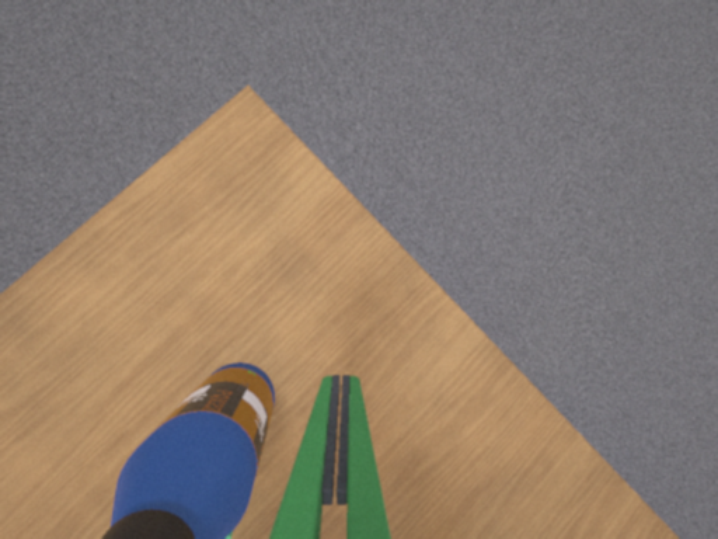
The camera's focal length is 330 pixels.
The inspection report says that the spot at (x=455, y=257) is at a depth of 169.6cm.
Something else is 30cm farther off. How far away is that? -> 199.6cm.
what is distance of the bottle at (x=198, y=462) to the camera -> About 17.5cm.
